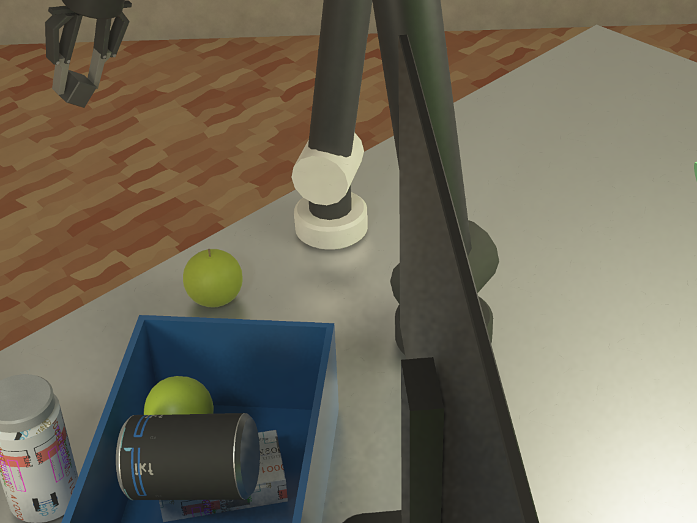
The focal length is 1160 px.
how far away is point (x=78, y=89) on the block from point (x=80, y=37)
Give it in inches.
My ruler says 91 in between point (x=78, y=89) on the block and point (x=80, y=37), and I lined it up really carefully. 91 in
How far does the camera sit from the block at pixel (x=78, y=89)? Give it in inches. 62.4 in
